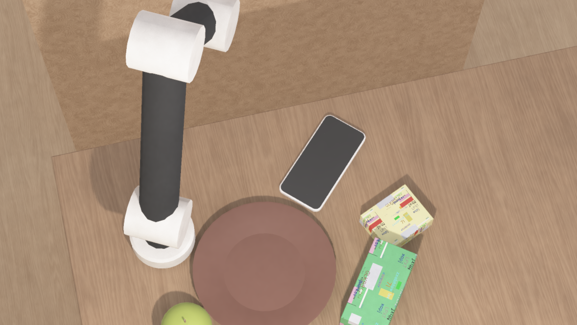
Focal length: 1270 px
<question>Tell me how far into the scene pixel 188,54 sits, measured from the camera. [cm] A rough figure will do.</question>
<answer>152</answer>
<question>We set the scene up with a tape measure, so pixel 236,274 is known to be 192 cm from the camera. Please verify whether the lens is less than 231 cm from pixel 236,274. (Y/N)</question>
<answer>Y.</answer>
